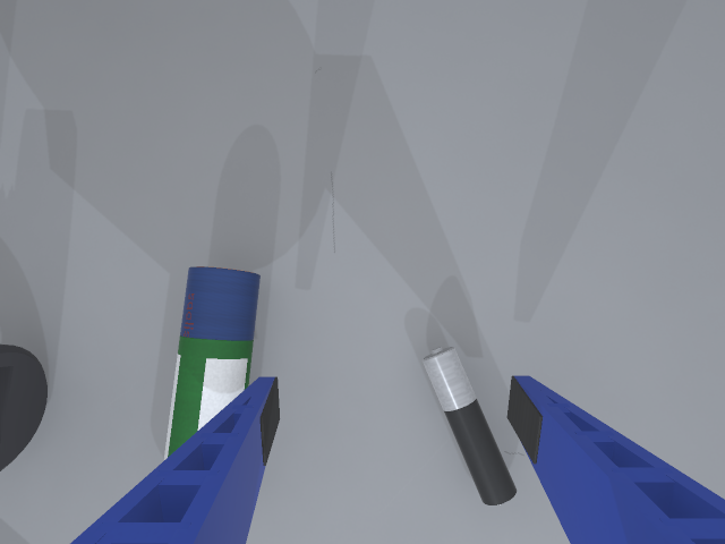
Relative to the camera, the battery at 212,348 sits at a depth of 11.3 cm.
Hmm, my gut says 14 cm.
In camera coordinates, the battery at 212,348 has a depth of 11.3 cm.
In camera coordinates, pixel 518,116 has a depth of 13.8 cm.
